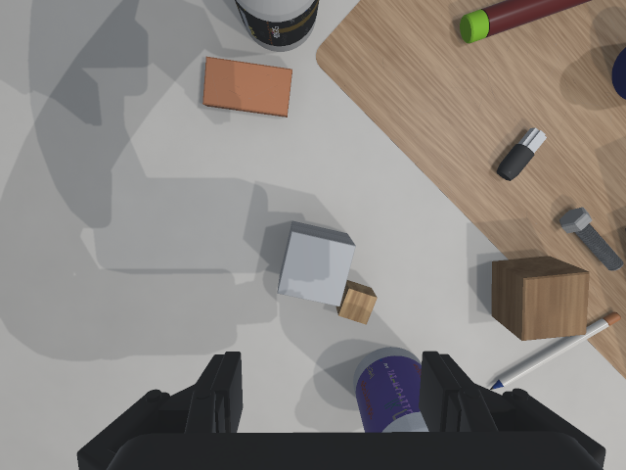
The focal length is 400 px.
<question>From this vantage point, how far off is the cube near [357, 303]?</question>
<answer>29.6cm.</answer>
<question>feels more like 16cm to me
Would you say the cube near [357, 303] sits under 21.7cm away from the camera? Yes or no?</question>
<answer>No.</answer>
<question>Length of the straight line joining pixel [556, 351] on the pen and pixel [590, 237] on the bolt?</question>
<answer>9.8cm.</answer>
